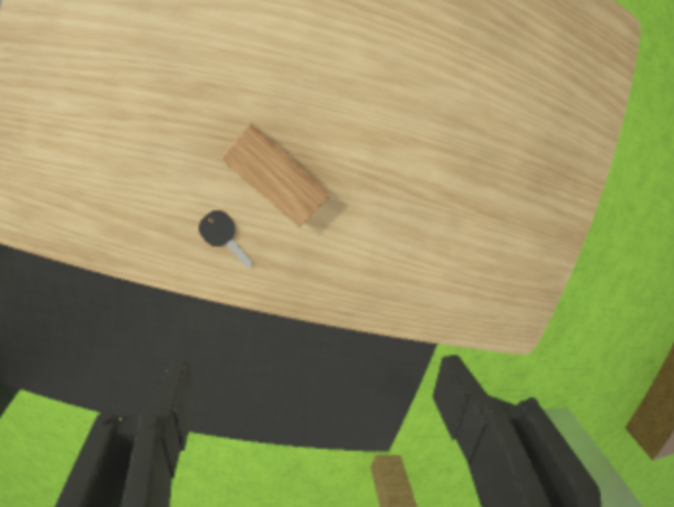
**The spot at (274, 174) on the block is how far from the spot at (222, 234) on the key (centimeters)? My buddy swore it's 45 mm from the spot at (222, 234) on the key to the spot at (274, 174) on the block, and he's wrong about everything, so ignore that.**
roughly 5.9 centimeters

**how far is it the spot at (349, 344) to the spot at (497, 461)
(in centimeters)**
roughly 21.7 centimeters

